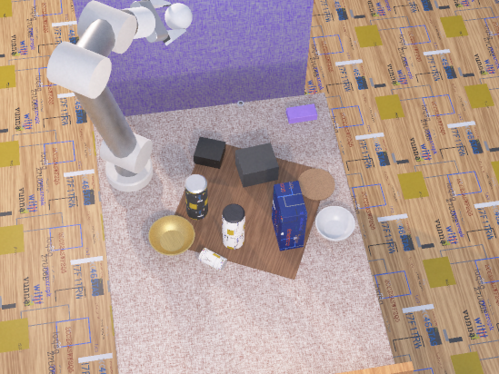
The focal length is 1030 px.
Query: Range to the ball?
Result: Somewhere near 8.1 ft.
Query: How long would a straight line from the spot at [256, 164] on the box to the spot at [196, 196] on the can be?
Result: About 0.7 ft.
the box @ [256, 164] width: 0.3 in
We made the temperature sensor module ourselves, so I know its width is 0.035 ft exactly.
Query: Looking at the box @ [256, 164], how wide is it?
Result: About 0.3 ft, going by the photo. Is 0.3 in a typo?
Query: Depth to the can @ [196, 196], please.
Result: 8 ft.
